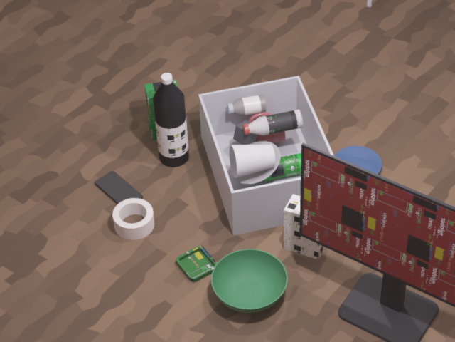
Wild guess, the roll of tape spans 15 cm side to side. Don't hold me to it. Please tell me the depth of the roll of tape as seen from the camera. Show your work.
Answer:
Physical span ≈ 11.1 cm
Edges: (113, 219), (153, 219)
Span in pixels = 153 - 113 = 40 px
Focal length ≈ 1100 px
Depth = focal length · physical span / span in pixels = 1100 · 11.1 / 40 = 305.2 cm
